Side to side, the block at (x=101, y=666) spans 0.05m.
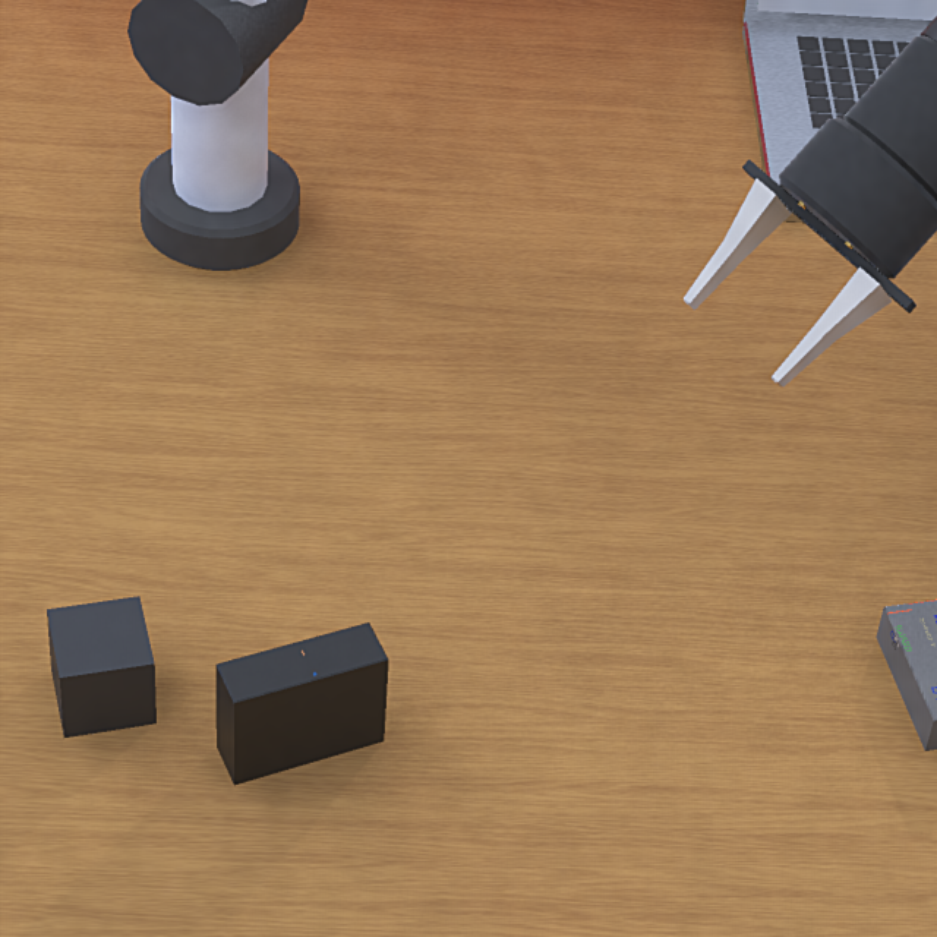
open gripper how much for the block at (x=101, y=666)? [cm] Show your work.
Actual span ≈ 5.0 cm (as stated)
So the width is 5.0 cm.
